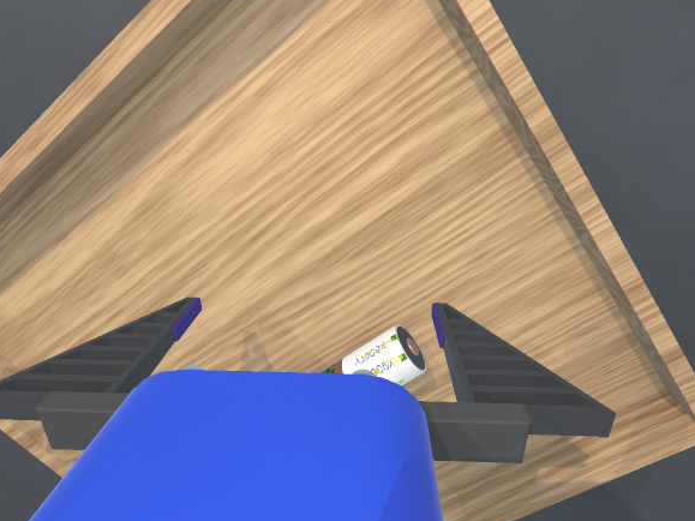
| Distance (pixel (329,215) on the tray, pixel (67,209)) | 10.1 cm |
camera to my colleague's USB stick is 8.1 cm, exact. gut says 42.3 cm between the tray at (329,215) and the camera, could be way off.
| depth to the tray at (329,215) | 15.3 cm |
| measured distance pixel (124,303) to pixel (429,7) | 16 cm |
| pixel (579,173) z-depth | 12.1 cm |
